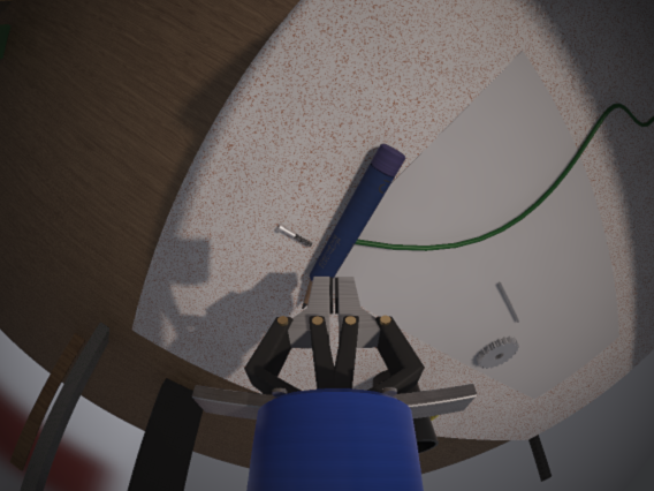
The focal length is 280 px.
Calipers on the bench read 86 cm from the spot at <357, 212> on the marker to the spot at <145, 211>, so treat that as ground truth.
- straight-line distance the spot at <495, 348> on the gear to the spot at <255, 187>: 26.8 cm
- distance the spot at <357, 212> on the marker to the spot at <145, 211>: 86 cm
